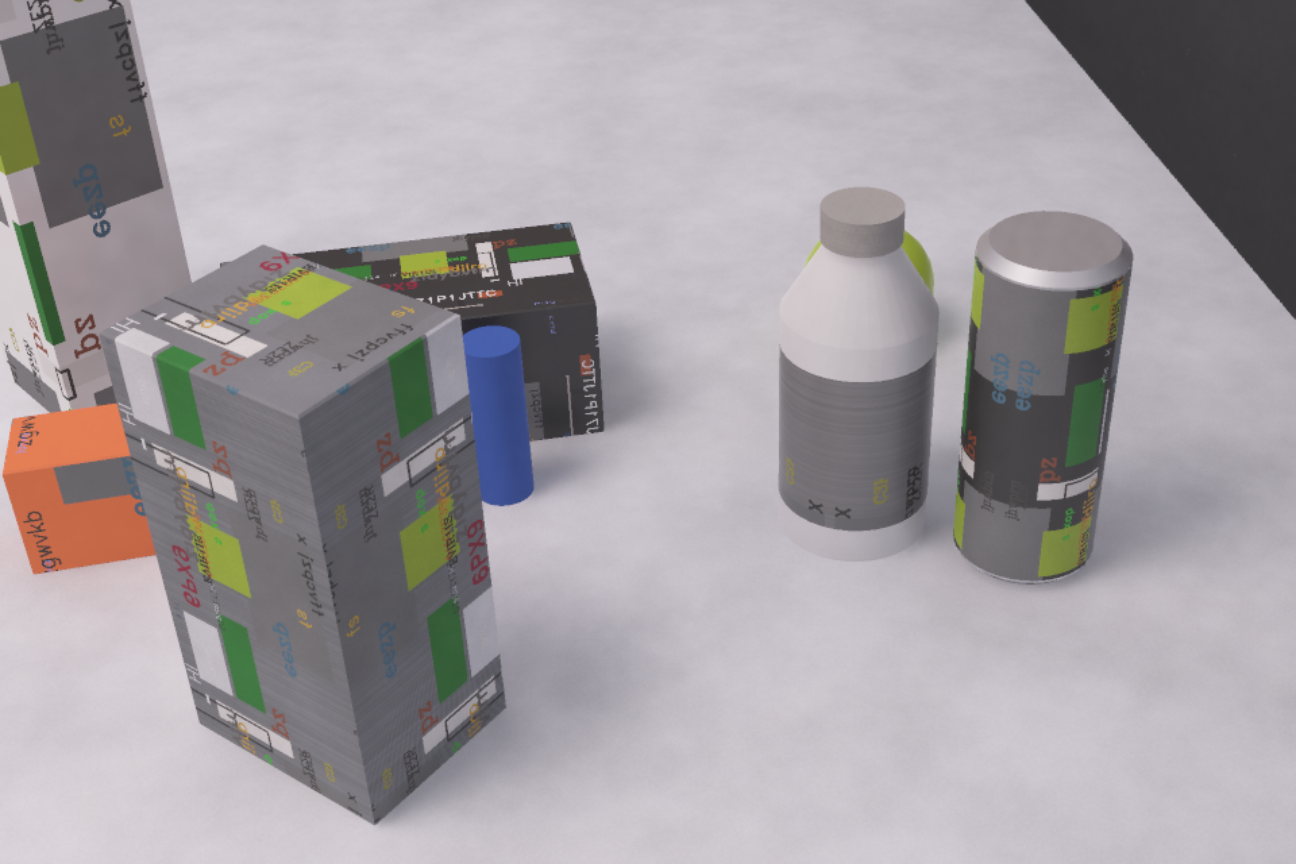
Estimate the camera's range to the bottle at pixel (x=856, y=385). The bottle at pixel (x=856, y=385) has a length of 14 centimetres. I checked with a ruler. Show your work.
Actual size ≈ 14.0 cm (from the question)
Opposite edges: (849, 561), (864, 187)
Size in the image = √((864 − 849)² + (561 − 187)²) = 374 px
Focal length ≈ 1680 px
Distance = focal length × actual size / size in the image = 1680 × 14.0 / 374 = 62.9 cm
